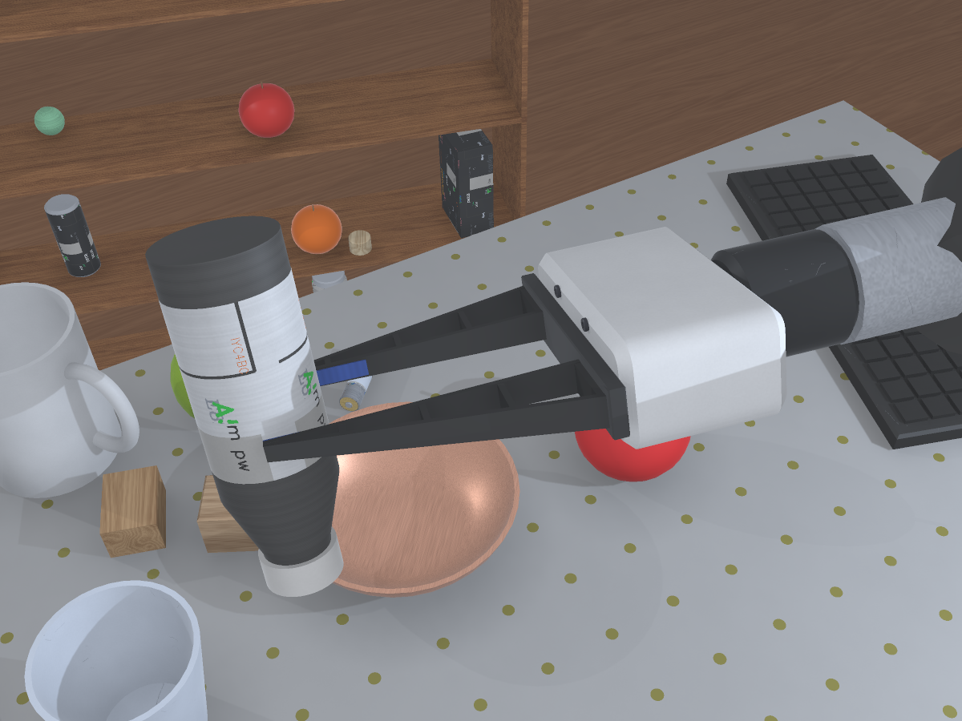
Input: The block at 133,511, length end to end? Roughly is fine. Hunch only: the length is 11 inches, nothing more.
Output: 2 inches end to end.
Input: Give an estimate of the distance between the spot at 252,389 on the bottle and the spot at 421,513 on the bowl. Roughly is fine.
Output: That's roughly 12 inches.
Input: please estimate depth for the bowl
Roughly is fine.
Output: About 25 inches.
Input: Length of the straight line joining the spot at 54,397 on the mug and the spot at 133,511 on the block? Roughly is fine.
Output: Roughly 3 inches.
